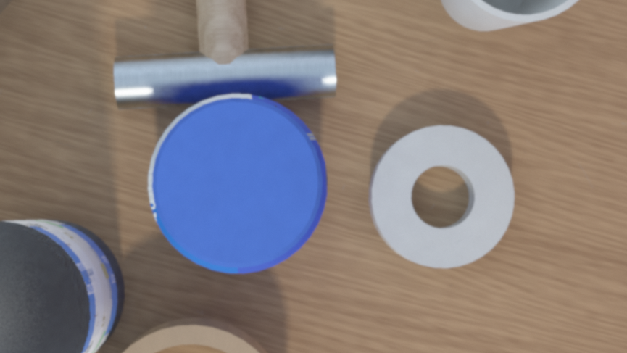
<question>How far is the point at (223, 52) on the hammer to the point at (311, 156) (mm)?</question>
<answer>It comes to 101 mm.</answer>
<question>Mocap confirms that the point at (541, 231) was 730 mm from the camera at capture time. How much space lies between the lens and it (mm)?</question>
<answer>It's 730 mm away.</answer>
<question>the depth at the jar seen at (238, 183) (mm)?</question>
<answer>The camera is 626 mm from the jar seen at (238, 183).</answer>
